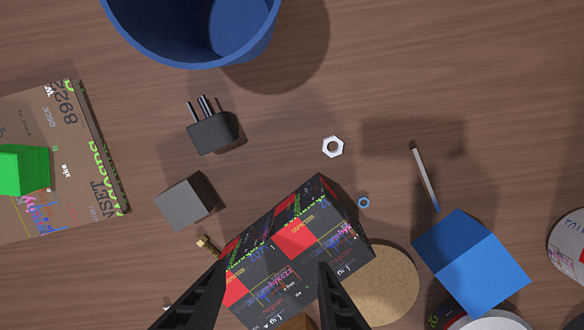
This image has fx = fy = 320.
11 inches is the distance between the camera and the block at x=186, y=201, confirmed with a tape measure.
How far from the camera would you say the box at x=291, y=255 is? 9.8 inches
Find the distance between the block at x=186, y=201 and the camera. 11 inches
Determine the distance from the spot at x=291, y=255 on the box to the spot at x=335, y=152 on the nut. 4.1 inches
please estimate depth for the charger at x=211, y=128 10.4 inches
